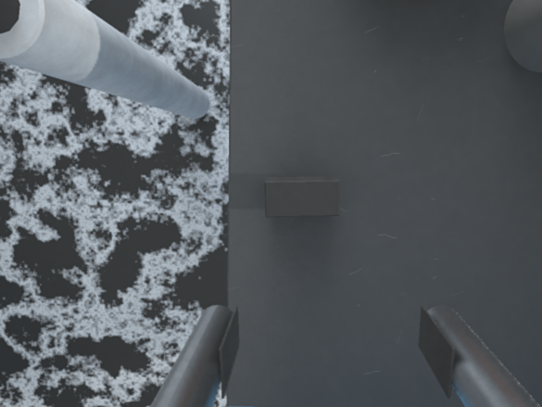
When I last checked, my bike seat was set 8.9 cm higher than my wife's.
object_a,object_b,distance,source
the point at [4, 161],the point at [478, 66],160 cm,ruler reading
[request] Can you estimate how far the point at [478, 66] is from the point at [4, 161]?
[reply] 160 cm.
